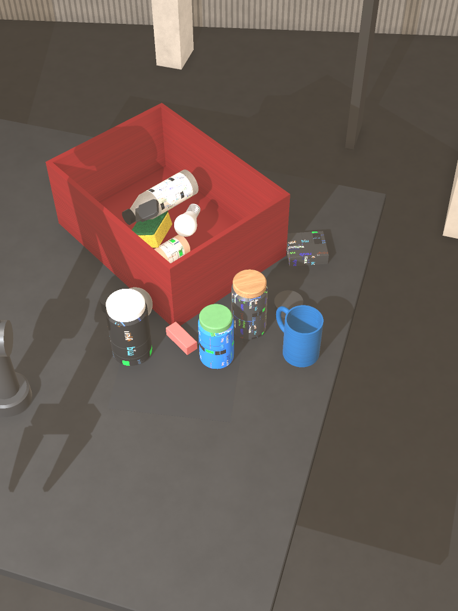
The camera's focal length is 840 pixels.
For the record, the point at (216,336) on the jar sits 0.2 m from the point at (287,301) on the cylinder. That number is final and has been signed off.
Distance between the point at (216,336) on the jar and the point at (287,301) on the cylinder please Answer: It comes to 0.2 m.
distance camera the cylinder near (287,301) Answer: The camera is 1.48 m from the cylinder near (287,301).
